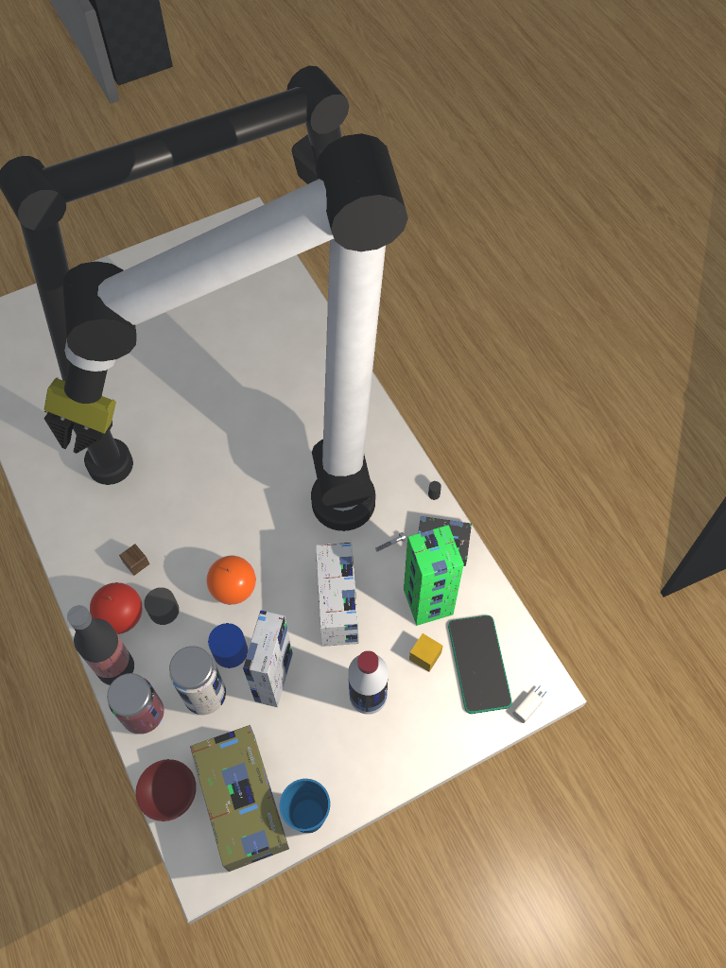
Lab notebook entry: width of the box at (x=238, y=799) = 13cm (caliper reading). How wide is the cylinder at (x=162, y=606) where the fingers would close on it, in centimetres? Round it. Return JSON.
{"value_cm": 6}
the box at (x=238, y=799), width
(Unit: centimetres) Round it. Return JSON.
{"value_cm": 13}
